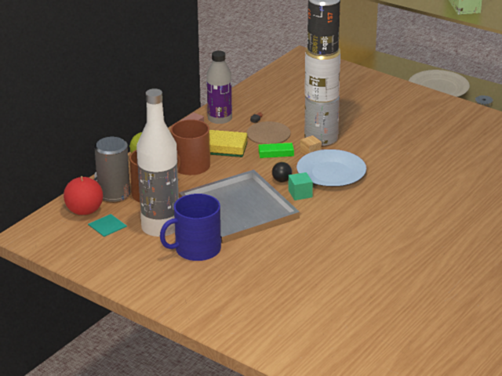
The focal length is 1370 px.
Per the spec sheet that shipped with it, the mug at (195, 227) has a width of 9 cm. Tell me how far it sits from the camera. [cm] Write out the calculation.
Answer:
Real size = 9.0 cm (given)
Endpoints: (161, 227), (220, 227)
Apparent size = 220 - 161 = 59 px
Distance from the camera = focal length * real size / apparent size = 1370 * 9.0 / 59 = 209.0 cm
